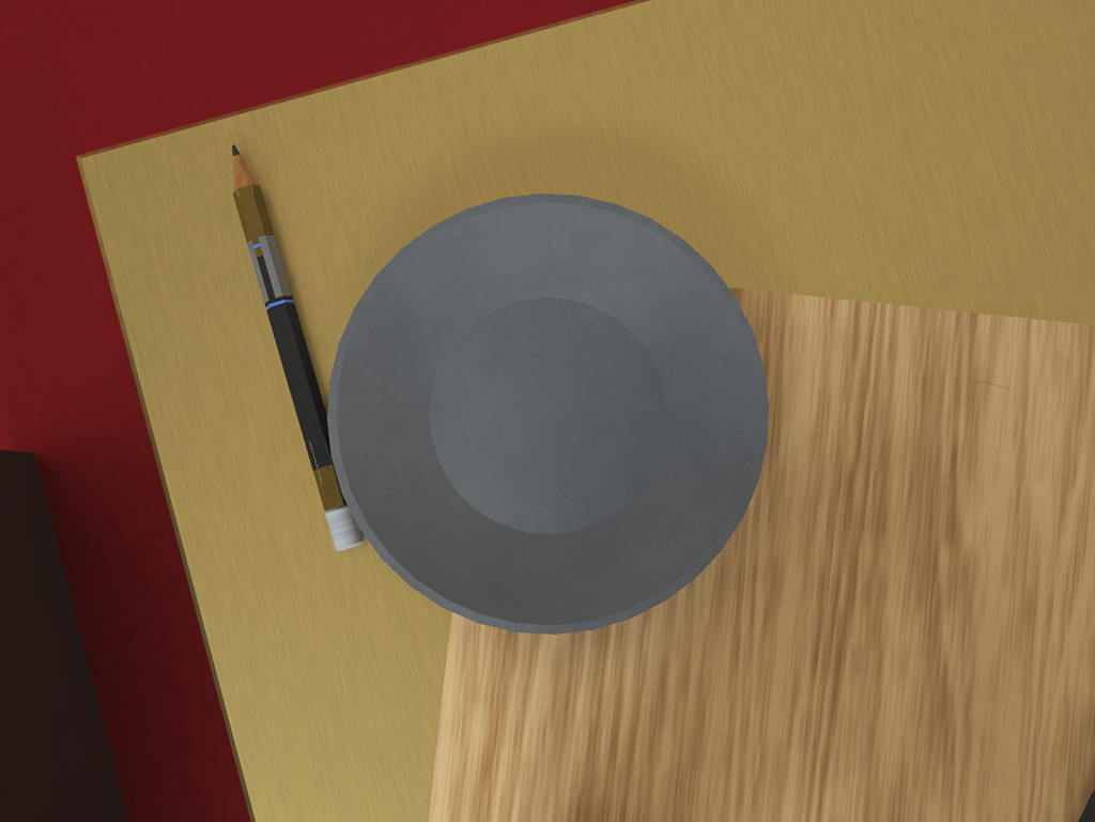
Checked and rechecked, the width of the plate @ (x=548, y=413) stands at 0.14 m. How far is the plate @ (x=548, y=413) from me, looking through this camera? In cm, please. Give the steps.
Actual span = 14.0 cm (given)
Opposite edges: (351, 512), (744, 315)
Span in the image = √((744 − 351)² + (512 − 315)²) = 440 px
Focal length ≈ 1410 px
Distance = focal length × actual span / span in the image = 1410 × 14.0 / 440 = 44.9 cm
